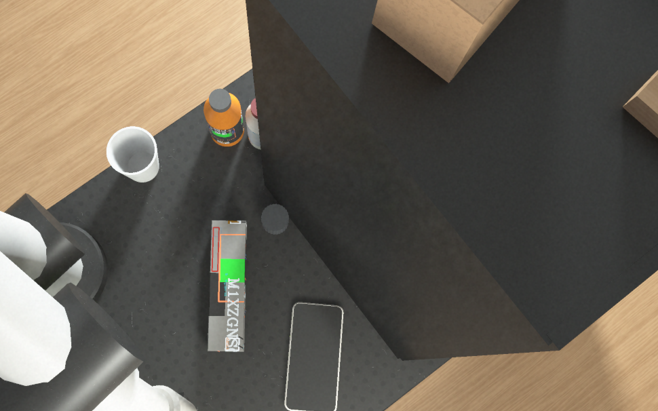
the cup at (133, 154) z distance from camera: 44.9 inches
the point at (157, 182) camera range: 44.9 inches
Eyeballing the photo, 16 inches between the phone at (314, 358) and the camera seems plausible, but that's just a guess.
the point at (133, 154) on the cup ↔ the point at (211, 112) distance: 6.7 inches
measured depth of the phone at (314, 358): 42.9 inches
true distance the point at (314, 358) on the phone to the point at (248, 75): 17.6 inches
